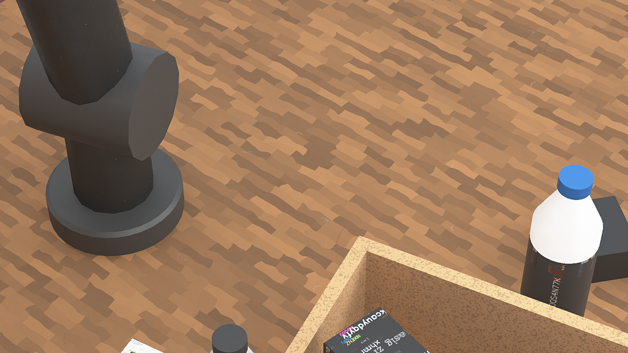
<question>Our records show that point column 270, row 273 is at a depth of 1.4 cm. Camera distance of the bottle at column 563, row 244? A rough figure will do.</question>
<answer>Approximately 1.2 m.</answer>
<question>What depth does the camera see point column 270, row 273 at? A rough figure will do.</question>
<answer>It looks closer to 1.4 m, so I'd double-check that 1.4 cm.</answer>
